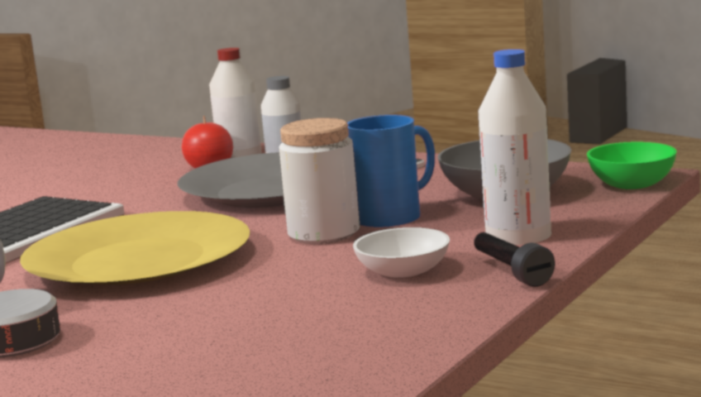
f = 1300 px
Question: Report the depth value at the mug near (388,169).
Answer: Approximately 1.375m.

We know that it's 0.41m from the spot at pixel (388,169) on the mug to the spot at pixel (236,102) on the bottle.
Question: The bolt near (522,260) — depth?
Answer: Approximately 1.161m.

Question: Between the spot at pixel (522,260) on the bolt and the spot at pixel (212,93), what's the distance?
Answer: Approximately 0.698m.

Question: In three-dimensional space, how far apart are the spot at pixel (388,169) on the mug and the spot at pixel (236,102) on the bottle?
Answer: 0.41m.

